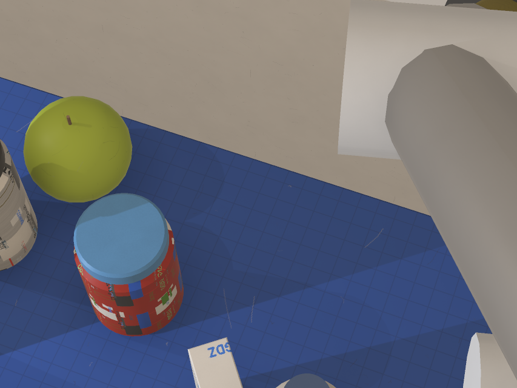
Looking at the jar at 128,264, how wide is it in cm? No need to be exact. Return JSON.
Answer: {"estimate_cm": 7}
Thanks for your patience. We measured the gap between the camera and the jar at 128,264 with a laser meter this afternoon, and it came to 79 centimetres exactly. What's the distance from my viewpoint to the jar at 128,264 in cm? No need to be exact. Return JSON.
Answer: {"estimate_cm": 79}
